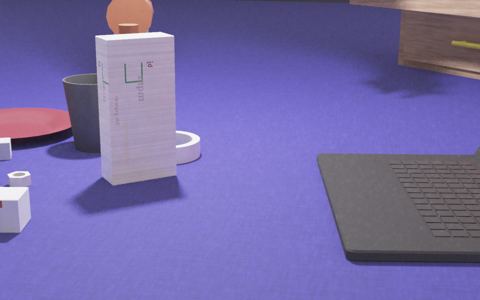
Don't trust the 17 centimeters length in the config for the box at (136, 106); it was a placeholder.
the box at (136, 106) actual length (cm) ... 19
